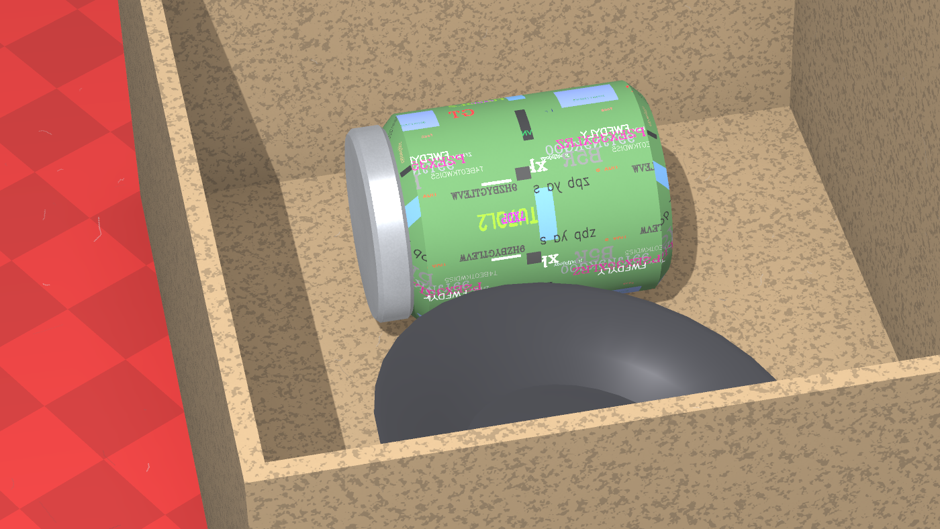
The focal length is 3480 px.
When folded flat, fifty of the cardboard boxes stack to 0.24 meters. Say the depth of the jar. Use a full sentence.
The z-distance from the camera to the jar is 1.4 meters.
